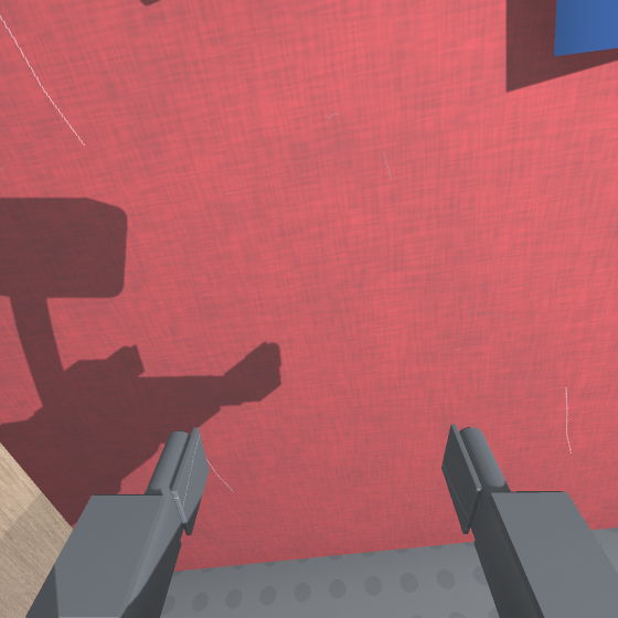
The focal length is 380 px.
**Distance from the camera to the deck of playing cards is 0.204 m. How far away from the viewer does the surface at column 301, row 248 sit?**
0.227 m

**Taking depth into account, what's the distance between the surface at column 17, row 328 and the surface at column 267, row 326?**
0.167 m

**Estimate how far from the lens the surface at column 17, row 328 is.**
0.253 m

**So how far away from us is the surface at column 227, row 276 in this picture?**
0.235 m

